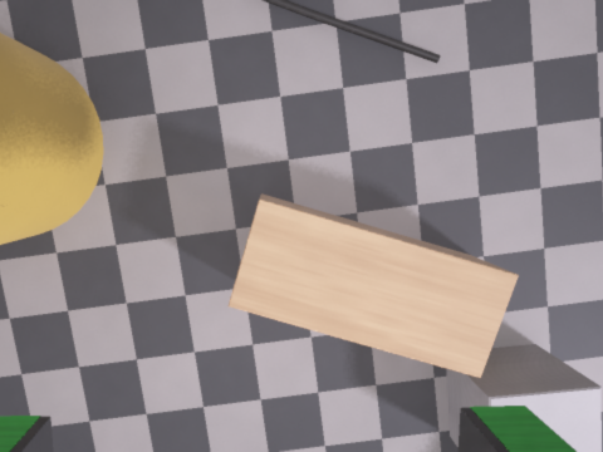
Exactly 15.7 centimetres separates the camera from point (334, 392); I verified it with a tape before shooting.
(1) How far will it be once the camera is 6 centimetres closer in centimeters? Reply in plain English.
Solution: That comes to 9.7 centimetres.
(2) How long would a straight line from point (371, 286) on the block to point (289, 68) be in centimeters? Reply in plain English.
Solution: It comes to 7.4 centimetres.
